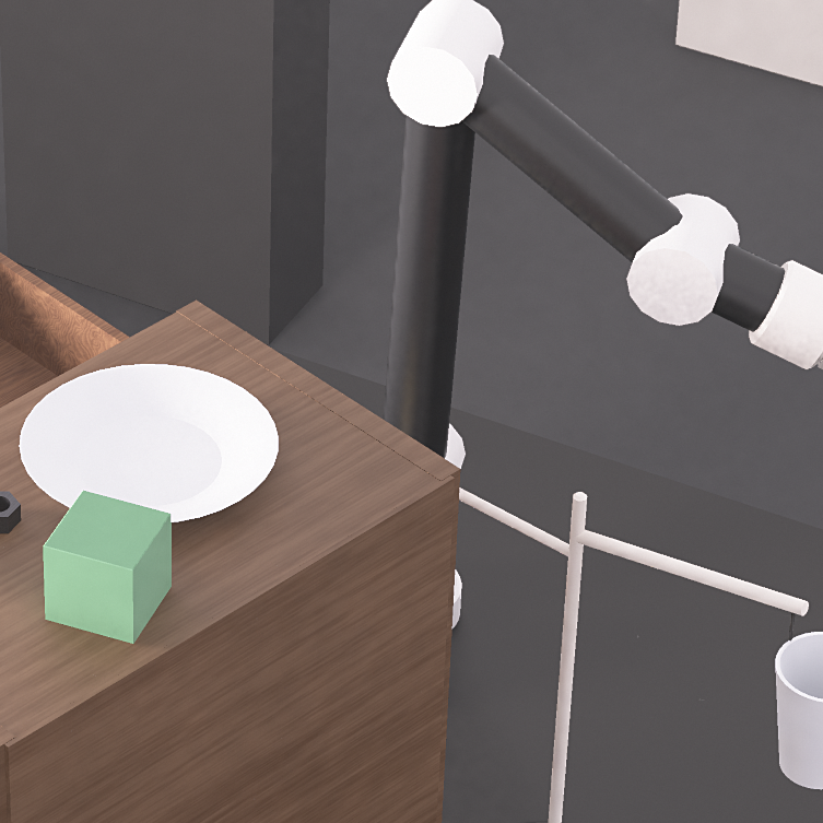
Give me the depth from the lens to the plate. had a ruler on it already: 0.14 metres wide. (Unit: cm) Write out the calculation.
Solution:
True span = 14.0 cm (given)
Opposite edges: (25, 423), (274, 457)
Apparent span = √((274 - 25)² + (457 - 423)²) = 251 px
Focal length ≈ 3980 px
Distance from the camera = focal length × true span / apparent span = 3980 × 14.0 / 251 = 222.0 cm
